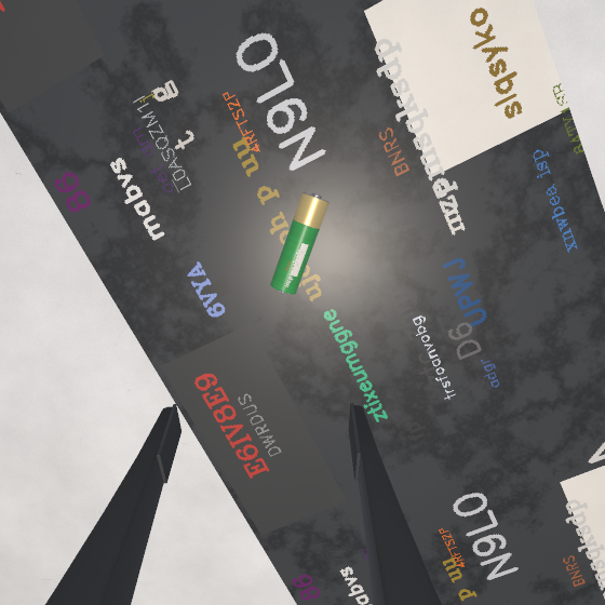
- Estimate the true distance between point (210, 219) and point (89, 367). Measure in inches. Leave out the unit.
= 4.5
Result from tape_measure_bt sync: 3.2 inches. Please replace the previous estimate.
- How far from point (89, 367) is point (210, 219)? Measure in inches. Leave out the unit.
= 3.2
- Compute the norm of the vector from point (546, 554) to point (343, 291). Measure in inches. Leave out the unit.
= 5.9
